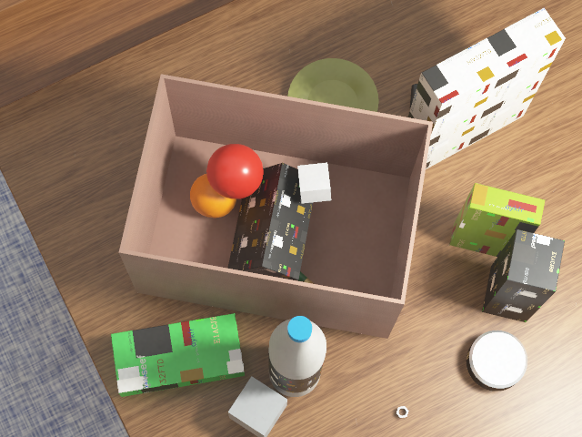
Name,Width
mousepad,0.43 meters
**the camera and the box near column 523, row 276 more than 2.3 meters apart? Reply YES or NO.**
NO

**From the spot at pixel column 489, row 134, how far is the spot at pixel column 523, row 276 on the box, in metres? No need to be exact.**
Around 0.3 meters, point to point.

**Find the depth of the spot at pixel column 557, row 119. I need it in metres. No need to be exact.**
Approximately 1.8 meters.

